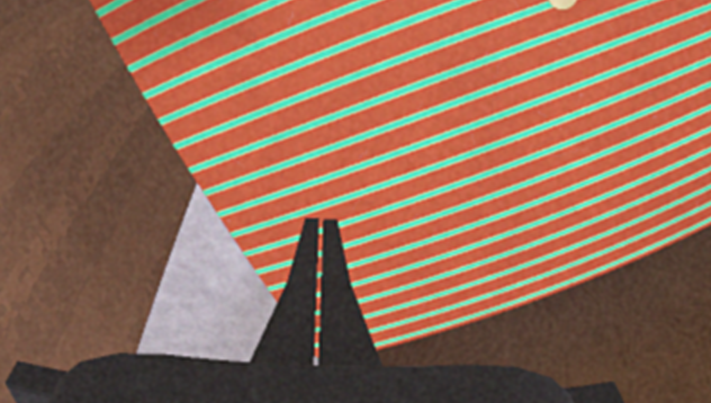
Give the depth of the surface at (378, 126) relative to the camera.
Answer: about 40cm
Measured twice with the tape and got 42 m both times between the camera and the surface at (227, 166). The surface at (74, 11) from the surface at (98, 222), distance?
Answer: about 40cm
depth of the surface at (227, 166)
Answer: About 42cm, going by the photo. Is 42 m a typo?
